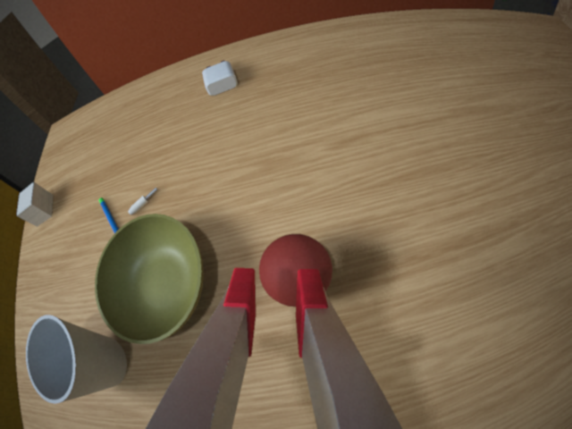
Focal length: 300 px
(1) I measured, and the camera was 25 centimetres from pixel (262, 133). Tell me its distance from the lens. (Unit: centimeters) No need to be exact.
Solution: 25 centimetres
